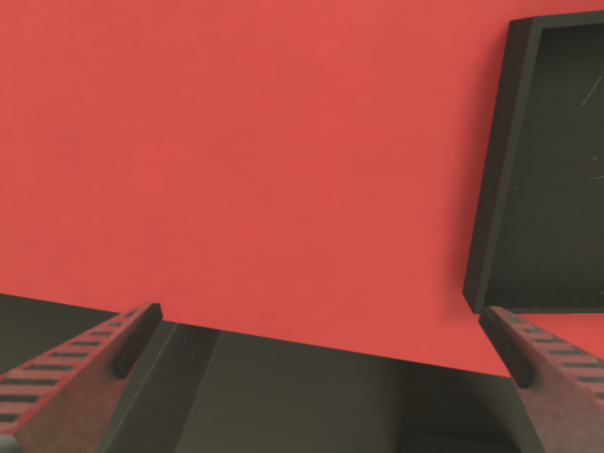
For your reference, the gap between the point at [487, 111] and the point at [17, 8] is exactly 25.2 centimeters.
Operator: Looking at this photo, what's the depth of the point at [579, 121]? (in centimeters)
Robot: 17.7
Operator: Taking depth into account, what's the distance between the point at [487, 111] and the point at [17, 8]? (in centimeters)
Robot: 25.2
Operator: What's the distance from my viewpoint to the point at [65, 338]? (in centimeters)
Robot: 122.1
